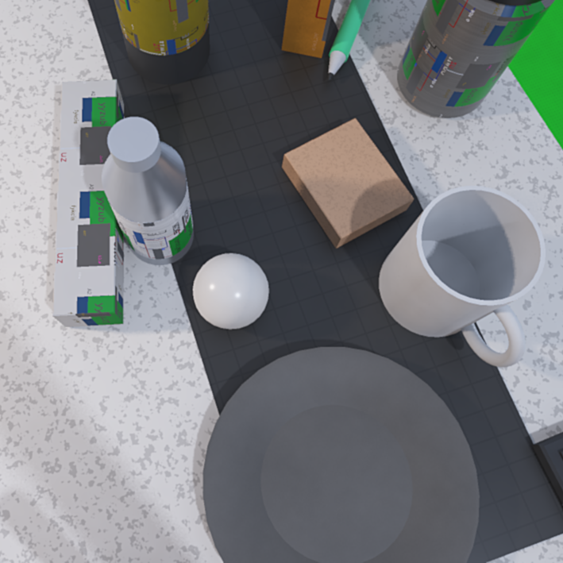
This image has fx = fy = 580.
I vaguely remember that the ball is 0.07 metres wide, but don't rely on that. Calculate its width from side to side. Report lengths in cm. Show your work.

Depth ≈ 42.1 cm
Edges: (193, 291), (268, 291)
Apparent span = 268 - 193 = 75 px
Actual span = depth * apparent span / focal length = 42.1 * 75 / 580 = 5.4 cm
